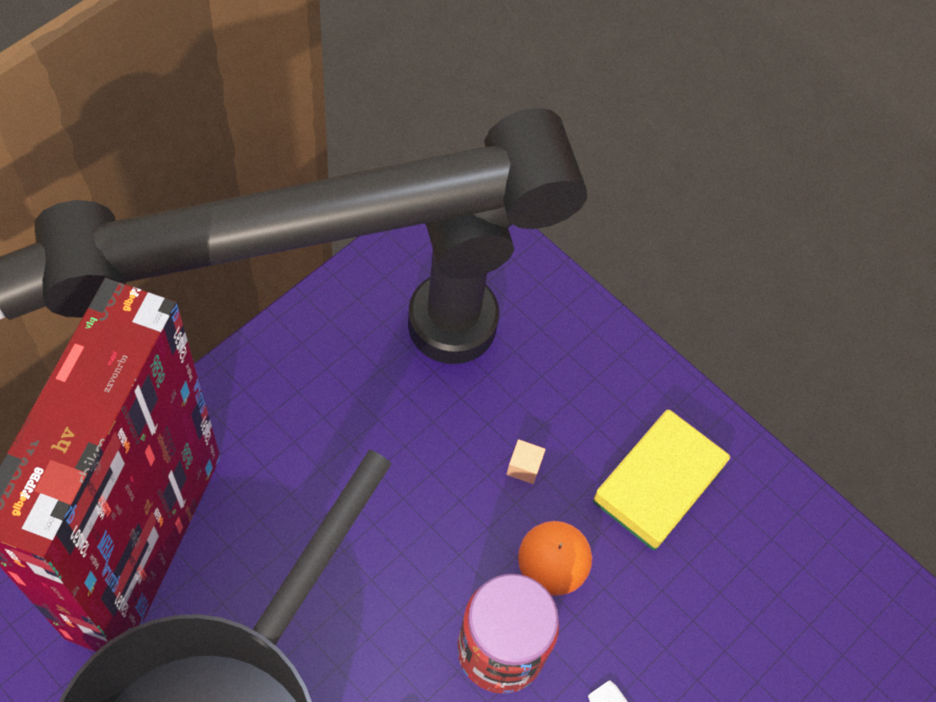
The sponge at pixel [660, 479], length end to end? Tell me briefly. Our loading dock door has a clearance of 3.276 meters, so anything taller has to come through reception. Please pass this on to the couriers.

Around 0.113 meters, longest side.

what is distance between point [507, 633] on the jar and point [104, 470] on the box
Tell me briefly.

I get 0.336 meters.

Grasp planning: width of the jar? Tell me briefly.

Just about 0.072 meters.

